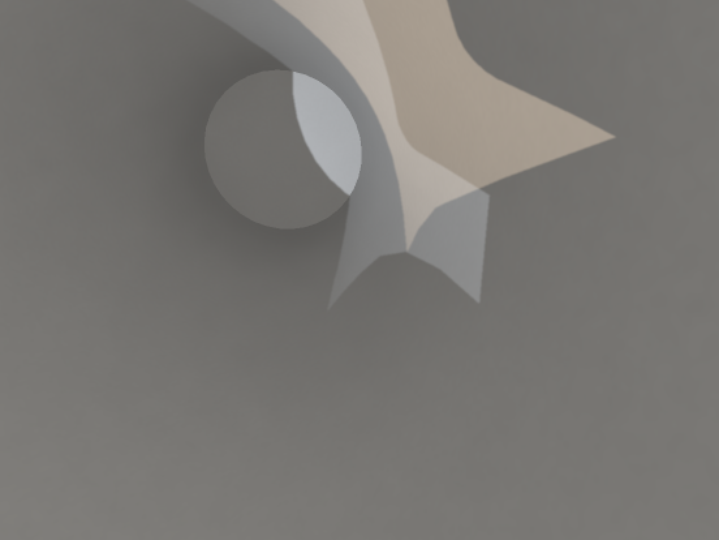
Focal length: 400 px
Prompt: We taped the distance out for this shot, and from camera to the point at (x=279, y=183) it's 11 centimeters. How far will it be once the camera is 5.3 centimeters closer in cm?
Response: 5.7 centimeters

